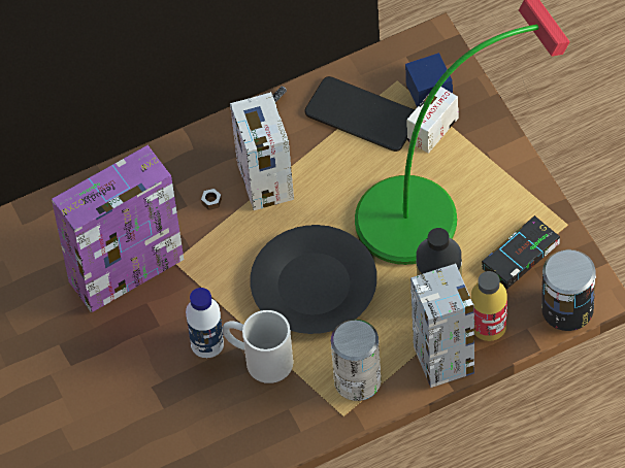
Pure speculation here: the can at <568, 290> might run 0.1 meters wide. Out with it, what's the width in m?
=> 0.07 meters
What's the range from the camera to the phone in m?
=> 4.92 meters
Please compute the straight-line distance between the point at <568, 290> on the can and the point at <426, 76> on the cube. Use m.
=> 0.45 meters
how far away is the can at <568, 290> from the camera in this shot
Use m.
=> 4.64 meters
